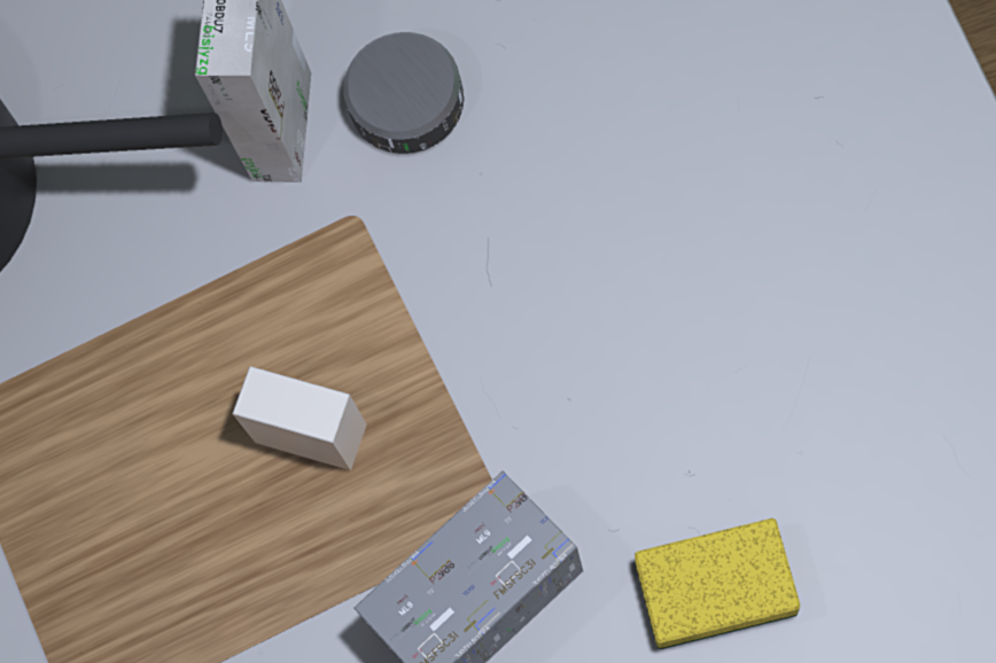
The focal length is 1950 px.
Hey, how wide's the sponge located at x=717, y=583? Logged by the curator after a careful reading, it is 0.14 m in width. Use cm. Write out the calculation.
Actual size = 14.0 cm, as given
So the width is 14.0 cm.
